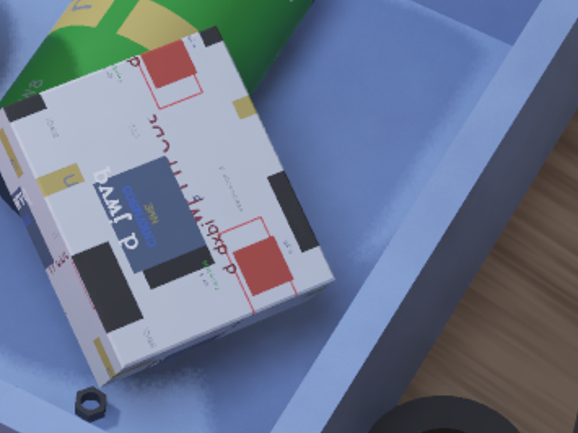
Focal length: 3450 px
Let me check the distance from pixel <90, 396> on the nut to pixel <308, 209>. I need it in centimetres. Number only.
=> 10.2
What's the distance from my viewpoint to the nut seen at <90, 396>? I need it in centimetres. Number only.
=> 109.9
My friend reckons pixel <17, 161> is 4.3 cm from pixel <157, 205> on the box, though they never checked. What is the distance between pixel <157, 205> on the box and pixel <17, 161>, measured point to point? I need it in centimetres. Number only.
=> 4.5
